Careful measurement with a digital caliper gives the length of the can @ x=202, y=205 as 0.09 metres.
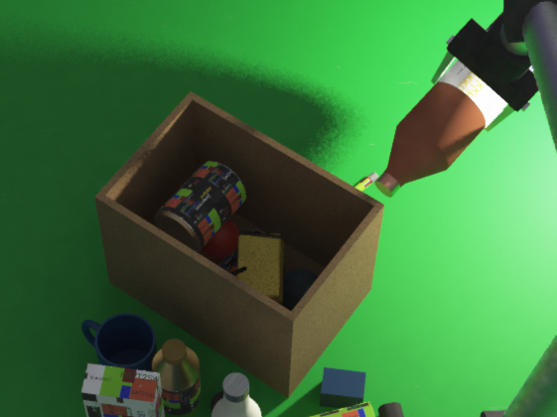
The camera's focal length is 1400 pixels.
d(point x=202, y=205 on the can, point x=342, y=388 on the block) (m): 0.23
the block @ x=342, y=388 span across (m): 0.04
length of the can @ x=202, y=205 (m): 0.09
